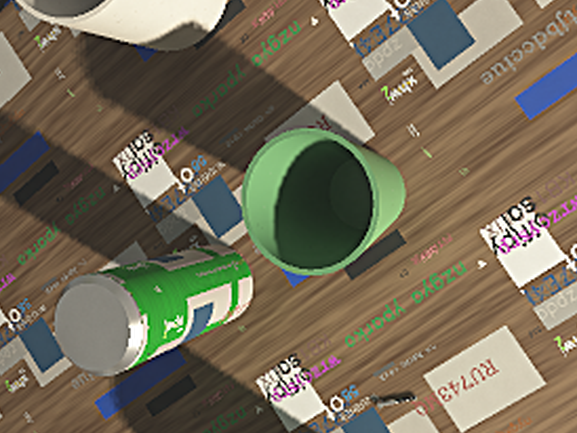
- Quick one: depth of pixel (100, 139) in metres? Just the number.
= 0.516
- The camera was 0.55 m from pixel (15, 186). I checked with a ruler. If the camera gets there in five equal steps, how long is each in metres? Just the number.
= 0.11
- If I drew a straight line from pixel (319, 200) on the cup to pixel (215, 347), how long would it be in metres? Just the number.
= 0.136
